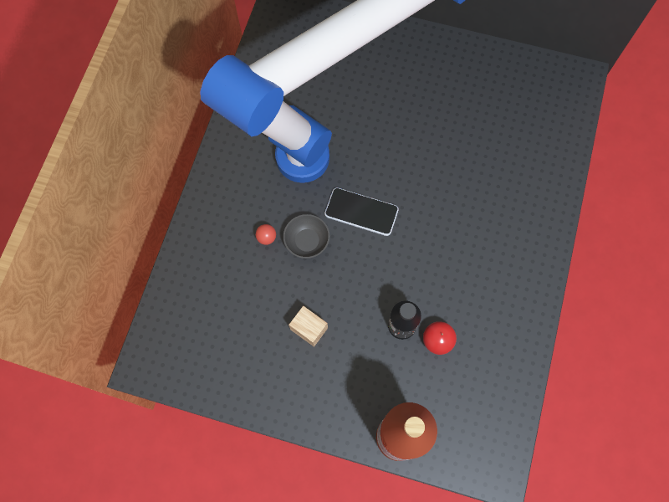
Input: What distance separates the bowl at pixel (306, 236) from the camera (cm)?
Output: 146
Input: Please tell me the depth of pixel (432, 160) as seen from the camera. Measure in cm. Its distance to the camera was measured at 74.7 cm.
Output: 74.7
